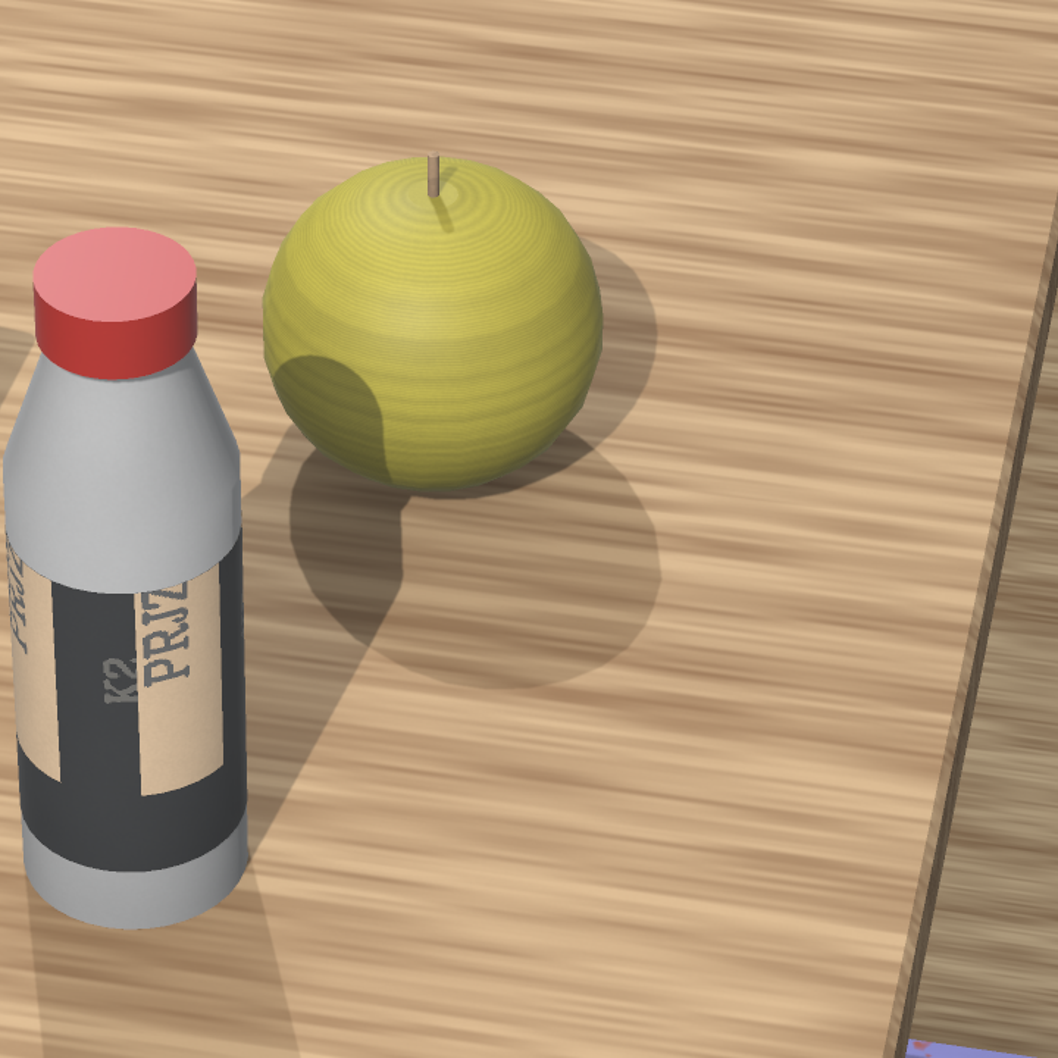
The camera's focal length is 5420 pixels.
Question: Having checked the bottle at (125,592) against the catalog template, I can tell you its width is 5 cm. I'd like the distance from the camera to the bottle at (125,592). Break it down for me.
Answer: True size = 5.0 cm (given)
Endpoints: (7, 581), (241, 574)
Apparent size = √((241 - 7)² + (581 - 574)²) = 234 px
Depth = focal length · true size / apparent size = 5420 · 5.0 / 234 = 115.8 cm
